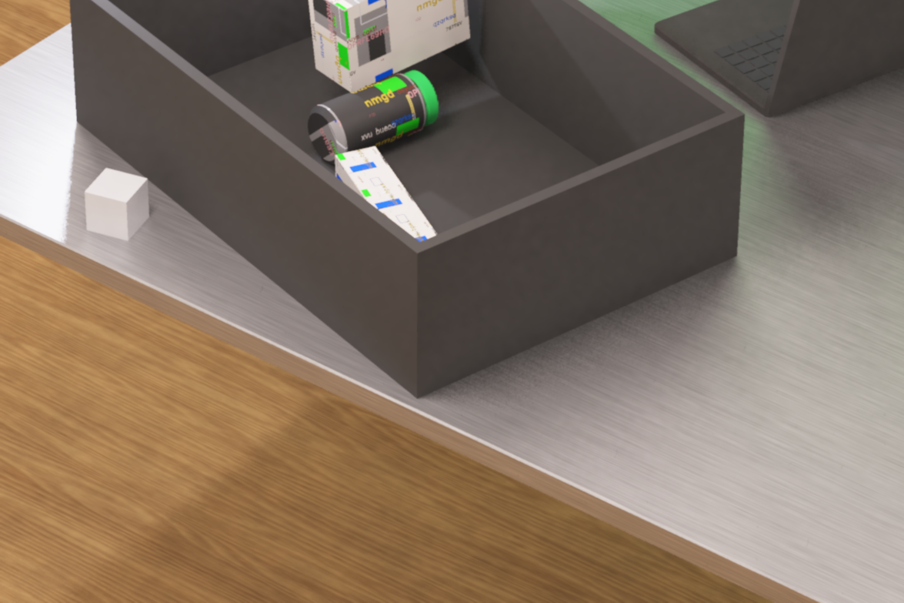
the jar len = 0.5 ft.
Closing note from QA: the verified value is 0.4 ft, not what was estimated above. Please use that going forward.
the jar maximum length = 0.4 ft.
